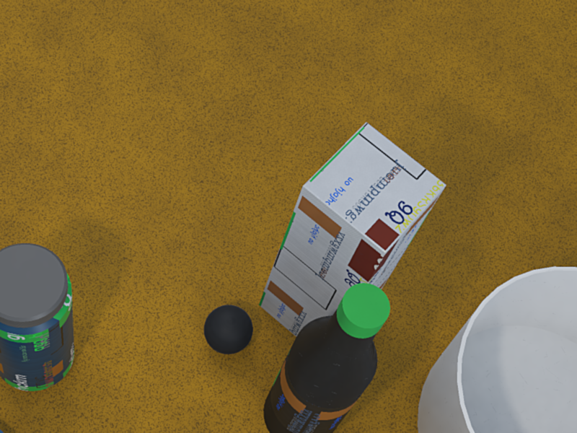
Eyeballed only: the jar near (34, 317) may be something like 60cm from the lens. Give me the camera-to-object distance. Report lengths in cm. 68.9cm
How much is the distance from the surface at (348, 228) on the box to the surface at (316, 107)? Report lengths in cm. 30.8cm
